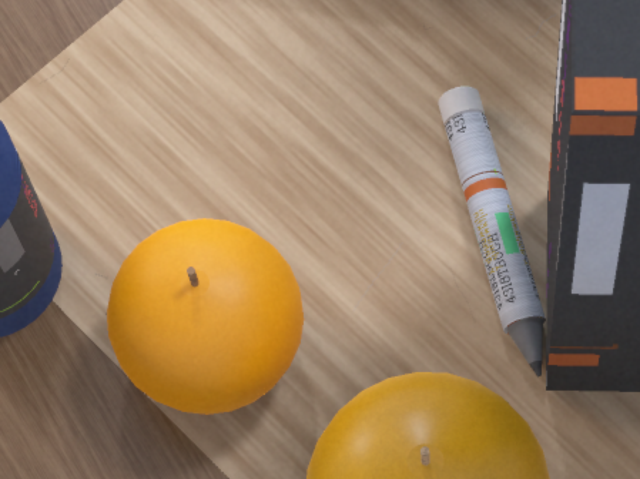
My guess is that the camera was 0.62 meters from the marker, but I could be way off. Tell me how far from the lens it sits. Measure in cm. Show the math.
Physical span ≈ 10.3 cm
Edge pixels: (456, 87), (539, 375)
Apparent span = sqrt((539 - 456)^2 + (375 - 87)^2) = 300 px
Focal length ≈ 2210 px
Distance = focal length * physical span / apparent span = 2210 * 10.3 / 300 = 75.9 cm
